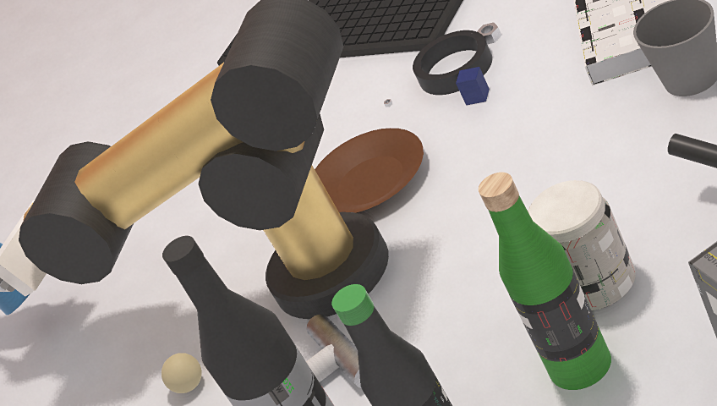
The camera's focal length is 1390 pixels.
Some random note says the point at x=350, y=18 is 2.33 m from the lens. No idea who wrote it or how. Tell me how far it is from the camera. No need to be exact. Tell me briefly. 1.91 m or so.
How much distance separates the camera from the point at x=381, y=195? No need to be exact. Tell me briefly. About 1.6 m.
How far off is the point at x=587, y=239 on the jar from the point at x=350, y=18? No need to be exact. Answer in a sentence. I'd say 0.73 m.
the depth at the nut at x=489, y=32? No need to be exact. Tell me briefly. Around 1.75 m.
